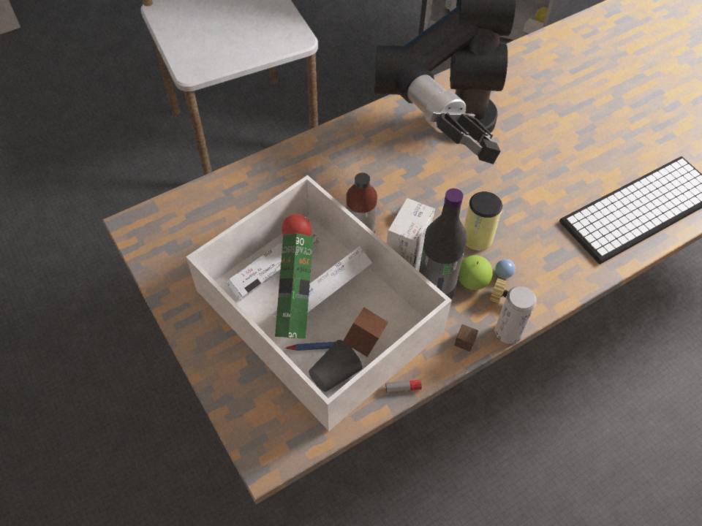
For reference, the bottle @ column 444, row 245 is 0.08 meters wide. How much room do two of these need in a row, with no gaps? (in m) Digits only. 0.16
